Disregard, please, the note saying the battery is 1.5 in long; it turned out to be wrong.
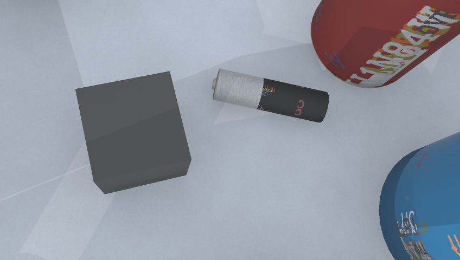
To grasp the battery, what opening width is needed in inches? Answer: 0.6
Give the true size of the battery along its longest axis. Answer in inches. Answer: 2
